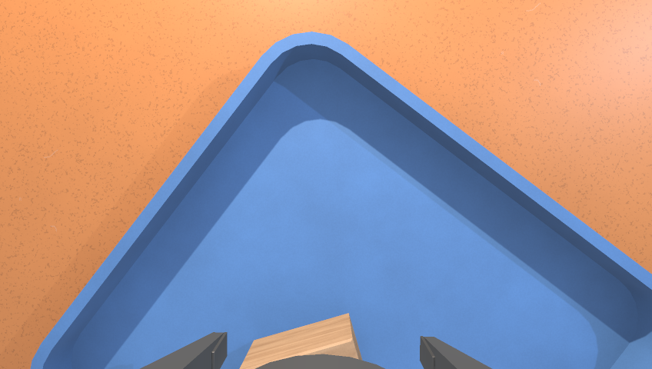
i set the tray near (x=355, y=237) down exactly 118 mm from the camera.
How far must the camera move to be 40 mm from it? 78 mm
